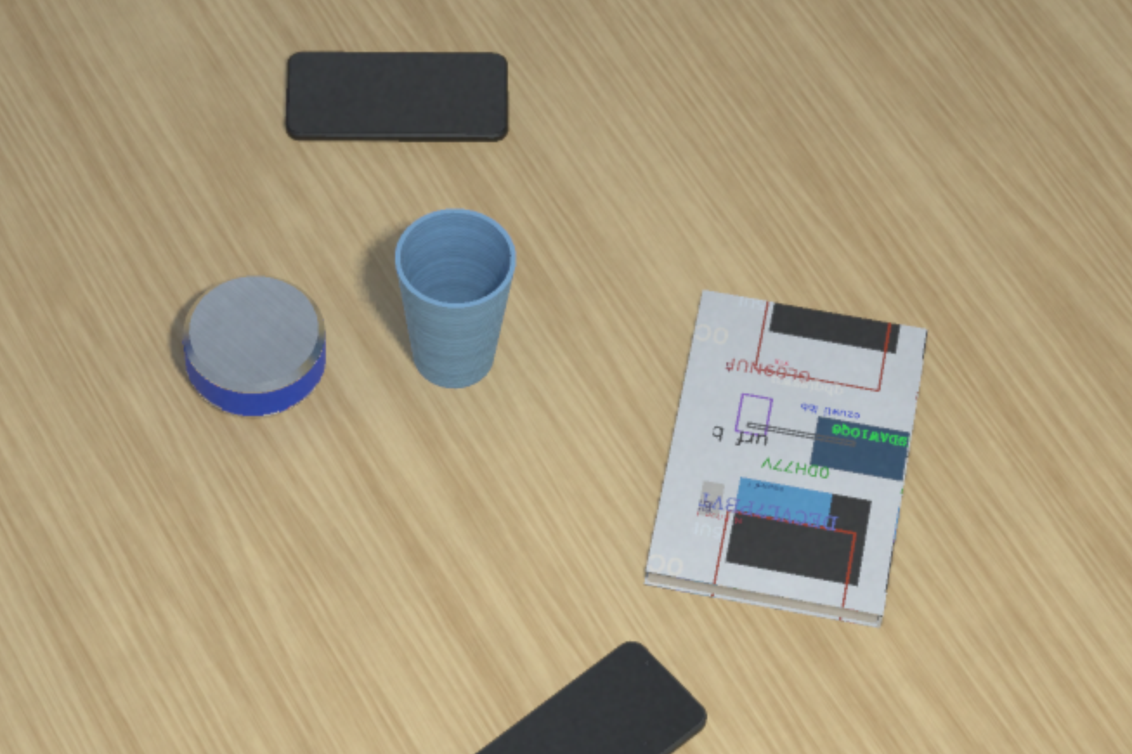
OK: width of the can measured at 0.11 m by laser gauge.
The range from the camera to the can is 2.6 m.
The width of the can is 0.11 m.
